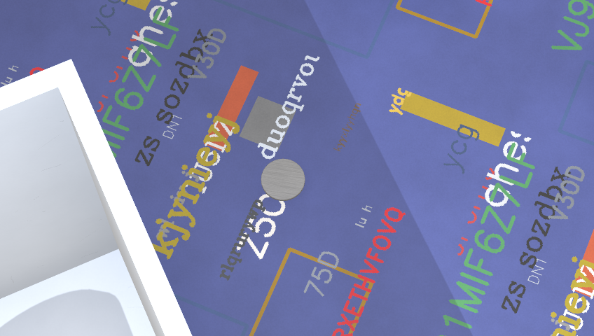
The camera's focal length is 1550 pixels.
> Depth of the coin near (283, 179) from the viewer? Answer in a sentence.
The scene depth at the coin near (283, 179) is 83.9 centimetres.
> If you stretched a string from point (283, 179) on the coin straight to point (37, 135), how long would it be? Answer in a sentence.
As the crow flies, point (283, 179) on the coin to point (37, 135) is 21.2 centimetres.
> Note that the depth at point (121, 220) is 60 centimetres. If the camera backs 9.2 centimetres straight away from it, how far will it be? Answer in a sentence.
That would be 69.2 centimetres.
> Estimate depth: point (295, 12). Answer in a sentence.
The distance from the camera to point (295, 12) is 87.4 centimetres.
